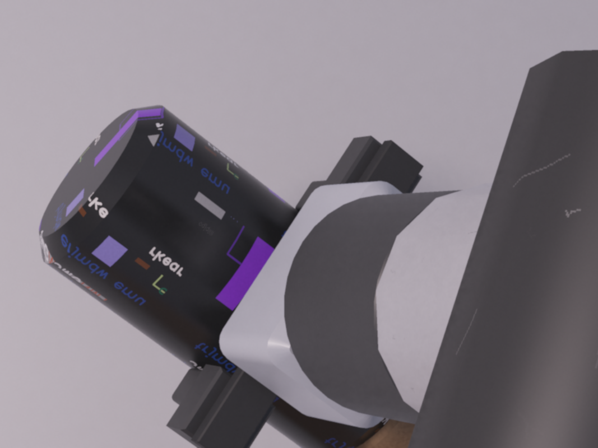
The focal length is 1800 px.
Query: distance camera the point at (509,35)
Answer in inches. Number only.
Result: 29.4
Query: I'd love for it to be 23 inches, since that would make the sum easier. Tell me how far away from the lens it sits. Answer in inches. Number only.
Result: 29.4
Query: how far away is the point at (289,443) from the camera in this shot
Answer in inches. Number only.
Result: 28
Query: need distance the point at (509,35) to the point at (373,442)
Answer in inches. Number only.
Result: 9.1
